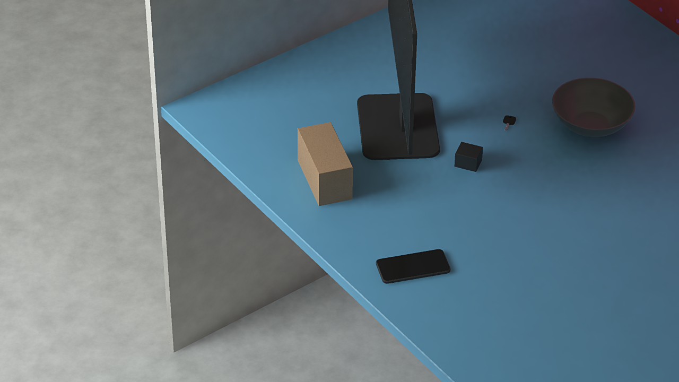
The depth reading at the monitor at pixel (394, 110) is 14.6 feet.
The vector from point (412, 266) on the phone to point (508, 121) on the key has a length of 1.7 feet.
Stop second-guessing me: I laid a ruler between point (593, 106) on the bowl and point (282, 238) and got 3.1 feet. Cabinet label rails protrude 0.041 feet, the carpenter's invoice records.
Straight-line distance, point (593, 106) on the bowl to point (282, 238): 3.1 feet.
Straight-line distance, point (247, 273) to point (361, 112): 2.4 feet.
